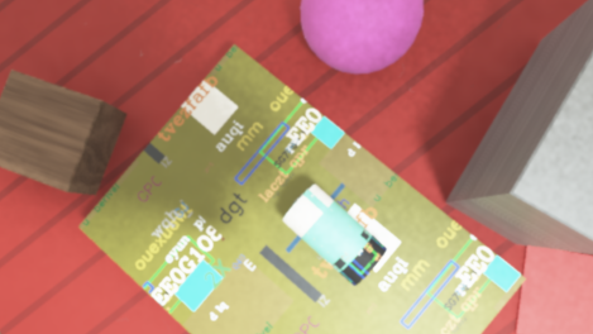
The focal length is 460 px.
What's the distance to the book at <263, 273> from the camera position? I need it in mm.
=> 252 millimeters
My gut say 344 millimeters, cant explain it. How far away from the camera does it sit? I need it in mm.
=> 252 millimeters
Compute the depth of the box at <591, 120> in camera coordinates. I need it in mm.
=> 176 millimeters
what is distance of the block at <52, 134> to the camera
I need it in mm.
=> 260 millimeters
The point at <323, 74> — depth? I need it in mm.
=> 287 millimeters
